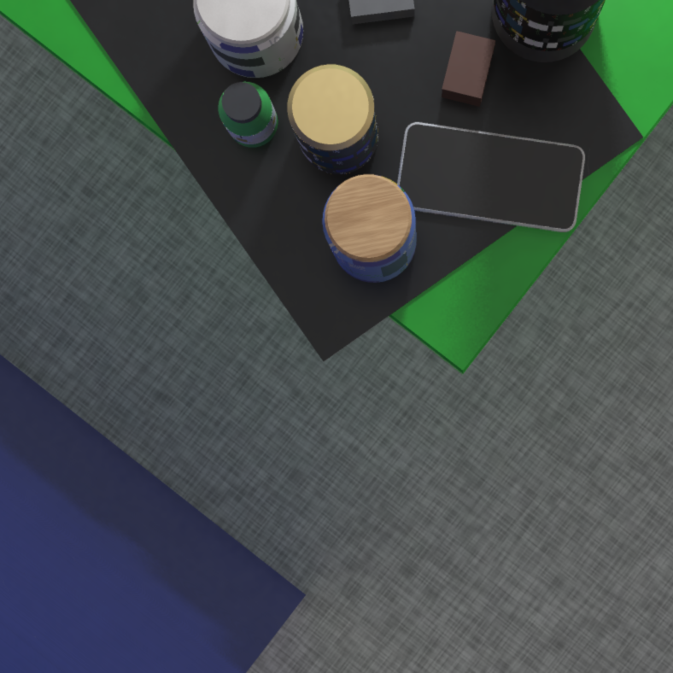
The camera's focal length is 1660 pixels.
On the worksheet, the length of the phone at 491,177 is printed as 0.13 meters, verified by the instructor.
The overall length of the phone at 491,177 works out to 0.13 meters.
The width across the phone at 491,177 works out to 0.06 meters.
